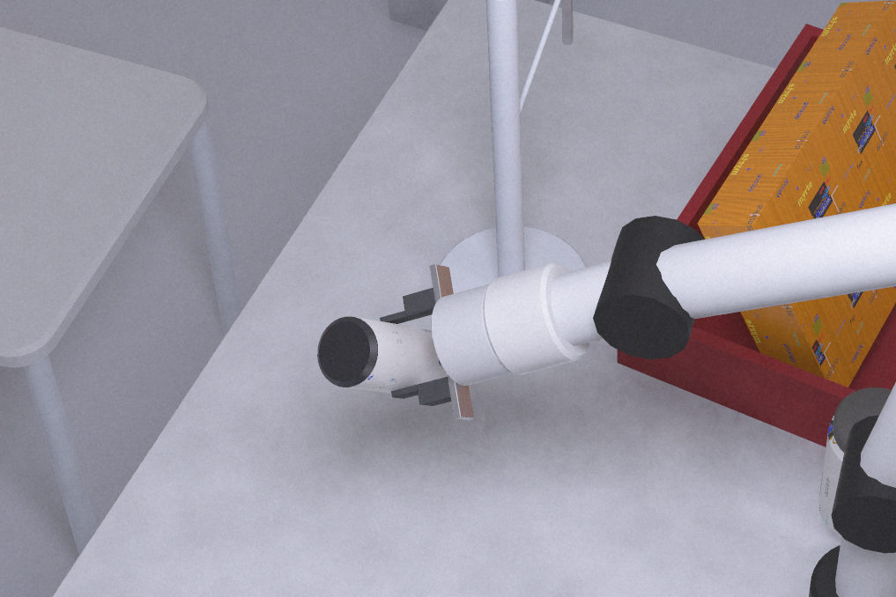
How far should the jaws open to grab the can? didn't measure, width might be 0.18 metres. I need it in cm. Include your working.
Depth ~ 172.9 cm
Endpoints: (378, 391), (388, 322)
Apparent span = sqrt((388 - 378)**2 + (391 - 322)**2) = 70 px
Focal length ~ 2310 px
Physical span = depth * apparent span / focal length = 172.9 * 70 / 2310 = 5.2 cm
